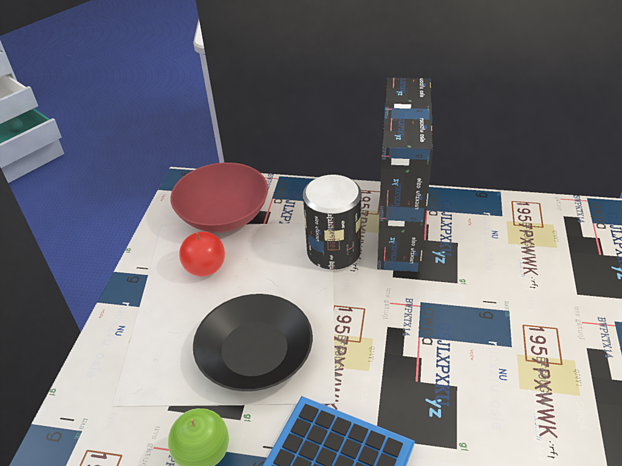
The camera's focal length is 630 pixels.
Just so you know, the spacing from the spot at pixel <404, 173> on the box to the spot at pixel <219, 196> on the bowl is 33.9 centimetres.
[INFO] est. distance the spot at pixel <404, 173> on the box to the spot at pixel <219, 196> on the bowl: 33.9 centimetres
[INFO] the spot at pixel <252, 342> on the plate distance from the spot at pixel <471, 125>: 66.2 centimetres
